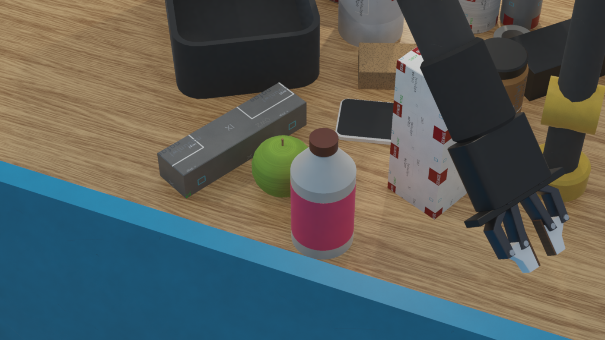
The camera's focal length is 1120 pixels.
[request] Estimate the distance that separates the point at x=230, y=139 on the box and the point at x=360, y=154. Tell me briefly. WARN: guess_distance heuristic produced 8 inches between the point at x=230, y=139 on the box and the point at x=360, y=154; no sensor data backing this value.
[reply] Around 6.2 inches, point to point.
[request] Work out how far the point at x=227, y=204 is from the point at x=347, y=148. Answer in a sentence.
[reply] I get 6.6 inches.
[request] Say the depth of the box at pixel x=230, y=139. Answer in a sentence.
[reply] The box at pixel x=230, y=139 sits about 51.4 inches away.
